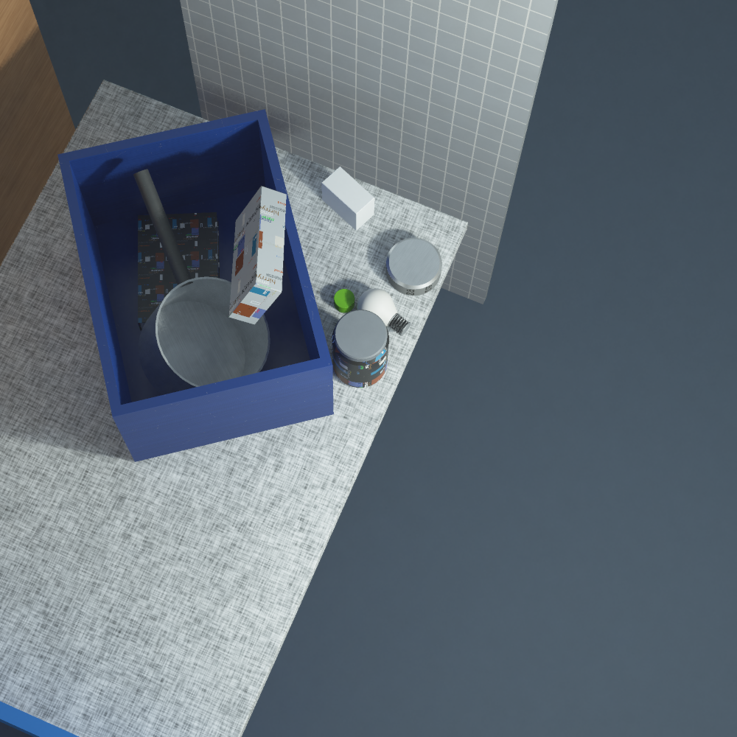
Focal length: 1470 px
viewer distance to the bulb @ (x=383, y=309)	2.18 meters
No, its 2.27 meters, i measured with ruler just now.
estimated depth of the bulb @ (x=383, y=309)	2.27 meters
